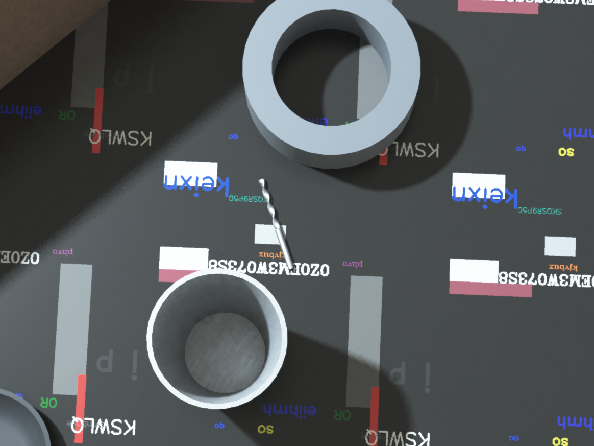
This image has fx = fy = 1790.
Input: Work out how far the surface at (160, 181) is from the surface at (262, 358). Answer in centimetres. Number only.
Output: 13.4
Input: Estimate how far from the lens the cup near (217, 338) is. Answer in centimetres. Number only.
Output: 115.5
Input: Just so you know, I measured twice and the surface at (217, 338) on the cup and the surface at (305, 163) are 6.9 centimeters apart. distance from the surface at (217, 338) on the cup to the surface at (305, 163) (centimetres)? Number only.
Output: 6.9
